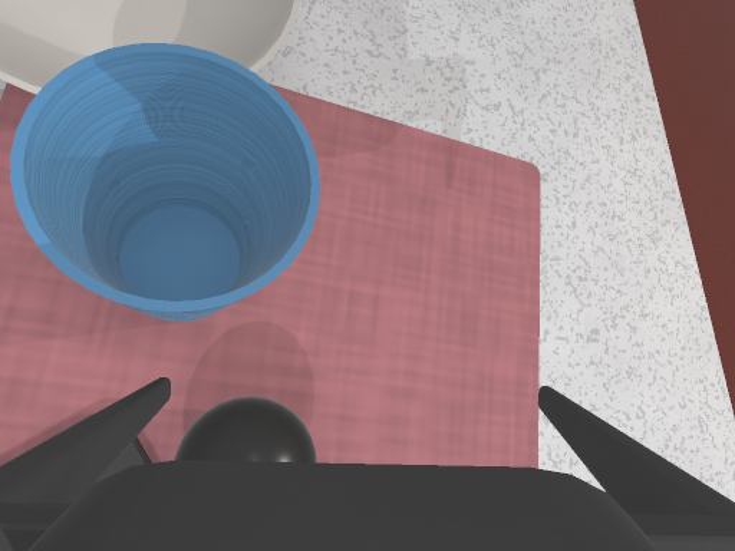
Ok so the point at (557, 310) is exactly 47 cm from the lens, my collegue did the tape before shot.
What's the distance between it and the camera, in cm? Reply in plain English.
Seen from the camera, the point at (557, 310) lies at a depth of 47 cm.
